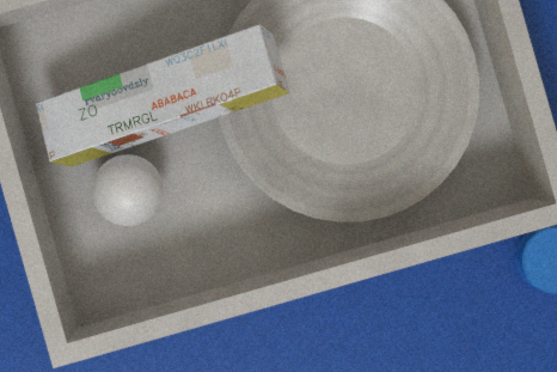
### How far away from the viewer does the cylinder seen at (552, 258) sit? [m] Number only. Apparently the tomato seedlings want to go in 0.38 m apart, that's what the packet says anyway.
0.95

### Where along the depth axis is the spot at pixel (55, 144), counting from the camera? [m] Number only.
0.91

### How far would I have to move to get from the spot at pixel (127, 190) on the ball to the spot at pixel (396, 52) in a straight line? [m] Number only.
0.23

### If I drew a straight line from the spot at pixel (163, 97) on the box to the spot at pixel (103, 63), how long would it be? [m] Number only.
0.09

